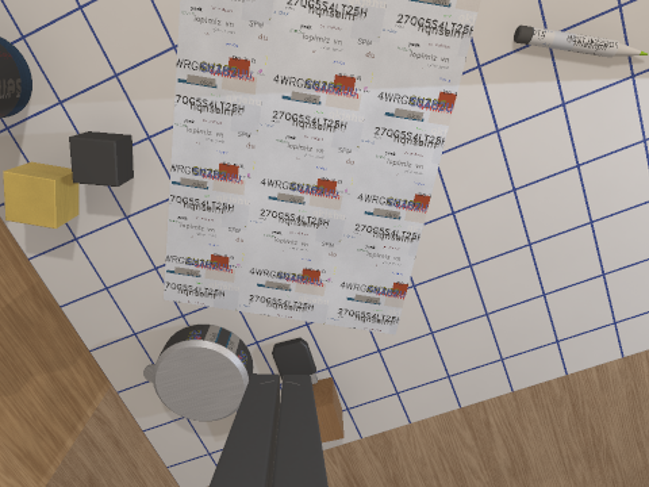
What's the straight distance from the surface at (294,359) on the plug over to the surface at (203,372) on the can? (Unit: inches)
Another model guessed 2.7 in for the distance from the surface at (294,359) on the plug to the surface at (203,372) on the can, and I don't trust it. 3.2 in
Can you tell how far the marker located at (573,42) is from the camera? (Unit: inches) 13.4 in
